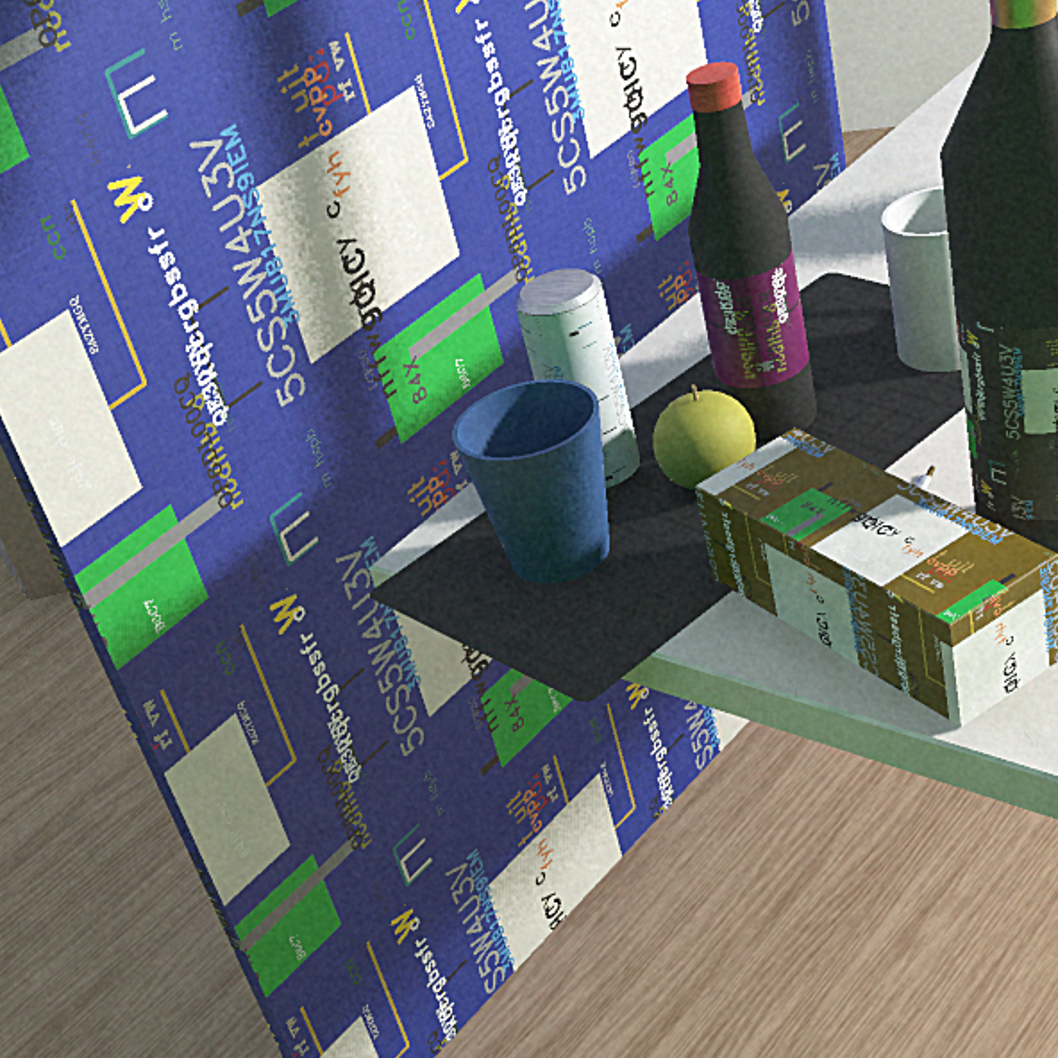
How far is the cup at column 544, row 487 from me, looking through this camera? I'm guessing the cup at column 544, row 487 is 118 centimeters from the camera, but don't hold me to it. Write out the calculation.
Actual span ≈ 7.4 cm
Edge pixels: (484, 508), (601, 454)
Apparent span = √((601 − 484)² + (508 − 454)²) = 129 px
Focal length ≈ 1890 px
Depth = focal length × actual span ÷ apparent span = 1890 × 7.4 ÷ 129 = 108.4 cm
